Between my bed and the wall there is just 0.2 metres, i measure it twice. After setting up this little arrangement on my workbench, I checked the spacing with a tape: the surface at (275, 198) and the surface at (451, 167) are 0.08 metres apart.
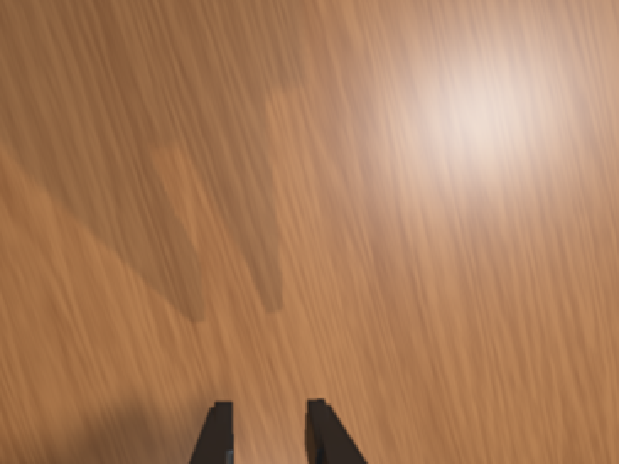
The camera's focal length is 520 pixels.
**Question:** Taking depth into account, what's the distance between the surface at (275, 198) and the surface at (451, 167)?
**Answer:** 0.08 metres.

